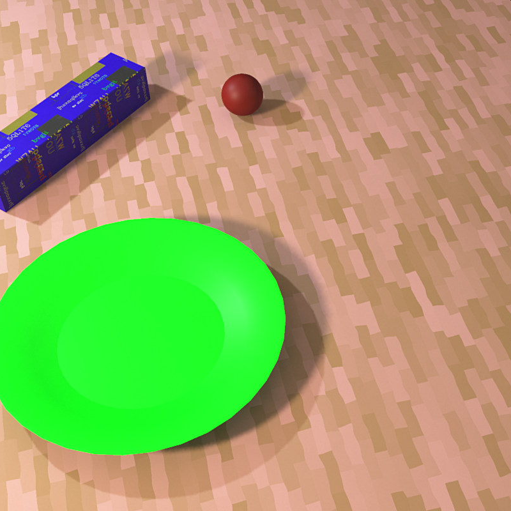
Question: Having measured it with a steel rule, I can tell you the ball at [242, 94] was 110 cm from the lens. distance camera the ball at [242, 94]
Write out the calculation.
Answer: Distance from the camera ~ 110.0 cm (as stated)
So the depth is 110.0 cm.
